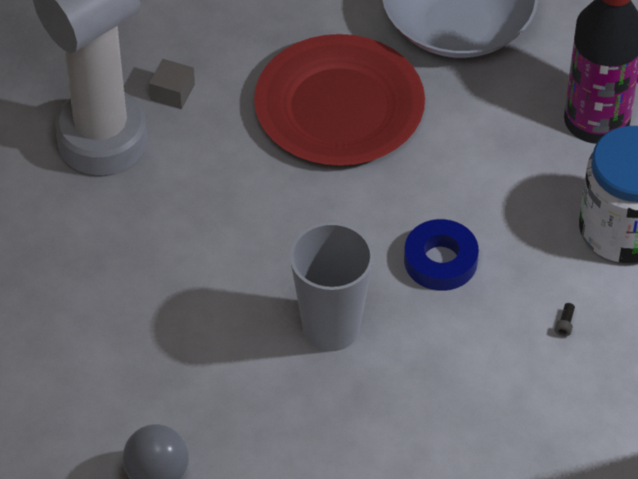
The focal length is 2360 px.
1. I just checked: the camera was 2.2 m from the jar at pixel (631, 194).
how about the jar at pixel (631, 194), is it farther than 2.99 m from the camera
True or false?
false
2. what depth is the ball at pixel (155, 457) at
That's 2.09 m.
